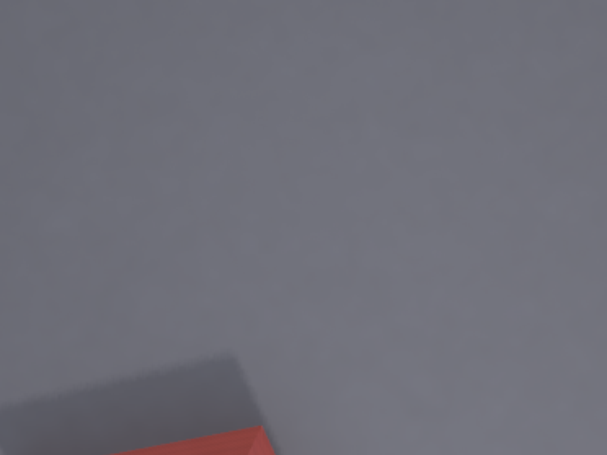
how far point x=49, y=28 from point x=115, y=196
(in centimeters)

approx. 6 cm

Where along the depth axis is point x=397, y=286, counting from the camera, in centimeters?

approx. 26 cm

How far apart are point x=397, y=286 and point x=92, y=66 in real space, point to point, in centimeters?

approx. 12 cm

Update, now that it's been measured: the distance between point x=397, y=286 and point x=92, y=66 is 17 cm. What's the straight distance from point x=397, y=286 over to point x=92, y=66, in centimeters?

17 cm

